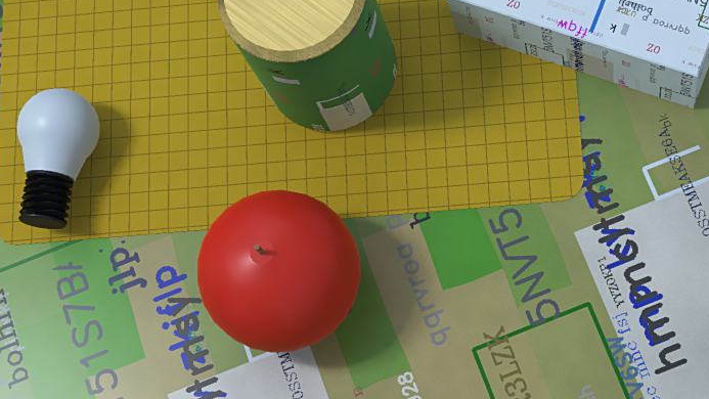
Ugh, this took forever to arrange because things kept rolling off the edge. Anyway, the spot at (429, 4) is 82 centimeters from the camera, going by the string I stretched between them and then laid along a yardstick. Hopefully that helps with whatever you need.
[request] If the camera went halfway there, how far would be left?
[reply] 41 centimeters.
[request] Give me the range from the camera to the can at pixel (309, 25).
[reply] ~70.8 centimeters.
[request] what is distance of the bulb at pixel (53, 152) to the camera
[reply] ~79.3 centimeters.
